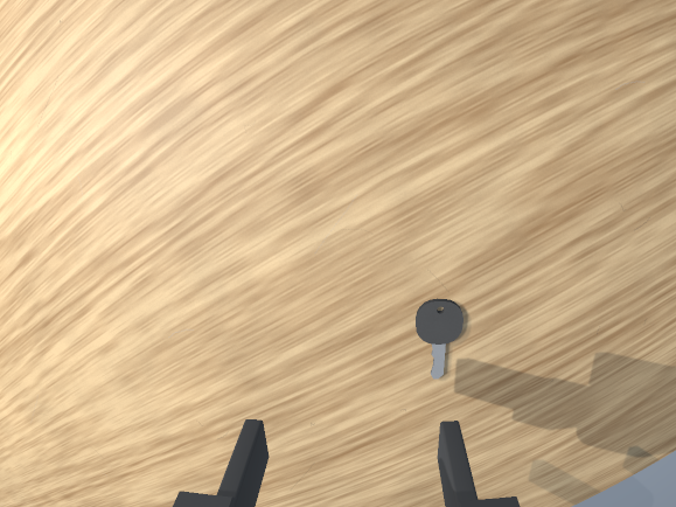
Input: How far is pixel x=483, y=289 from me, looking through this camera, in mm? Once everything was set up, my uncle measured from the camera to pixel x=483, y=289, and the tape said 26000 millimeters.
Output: 26000 millimeters can't be right. It looks like about 243 millimeters.
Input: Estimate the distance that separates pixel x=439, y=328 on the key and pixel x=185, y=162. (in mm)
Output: About 164 millimeters apart.
